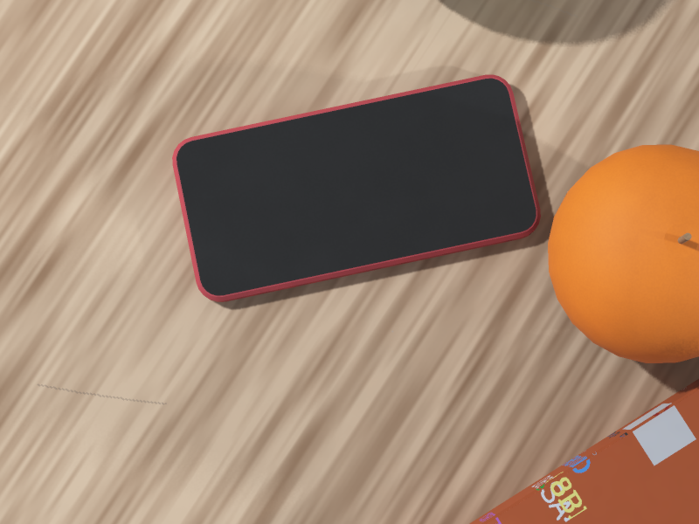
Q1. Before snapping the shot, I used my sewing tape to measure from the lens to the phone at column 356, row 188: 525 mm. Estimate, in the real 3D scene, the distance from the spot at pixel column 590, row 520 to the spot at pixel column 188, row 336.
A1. 166 mm

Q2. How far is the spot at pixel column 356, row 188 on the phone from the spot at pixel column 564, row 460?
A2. 131 mm

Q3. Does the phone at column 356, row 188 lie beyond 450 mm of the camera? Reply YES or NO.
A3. YES

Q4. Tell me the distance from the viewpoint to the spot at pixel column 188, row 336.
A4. 527 mm

